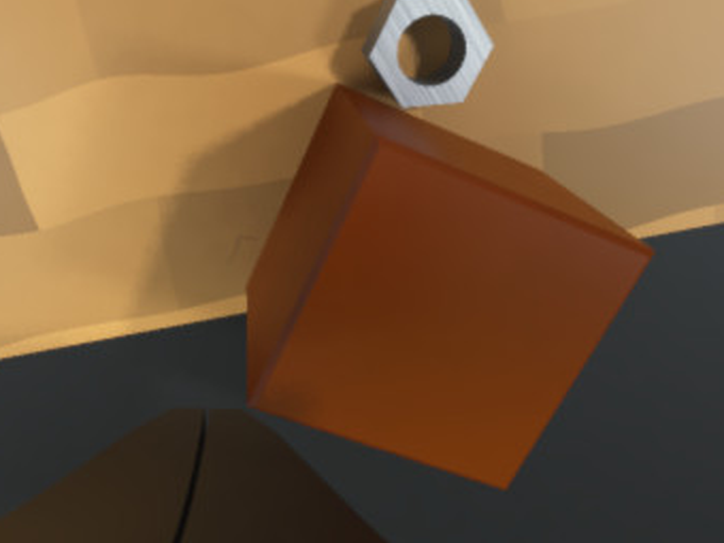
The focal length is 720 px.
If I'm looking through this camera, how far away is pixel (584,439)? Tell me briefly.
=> Close to 24cm.
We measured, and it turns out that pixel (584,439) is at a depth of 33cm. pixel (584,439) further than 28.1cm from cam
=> yes
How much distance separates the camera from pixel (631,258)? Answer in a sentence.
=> The camera is 19.8cm from pixel (631,258).
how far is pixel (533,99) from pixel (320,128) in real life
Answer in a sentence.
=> I get 7.9cm.
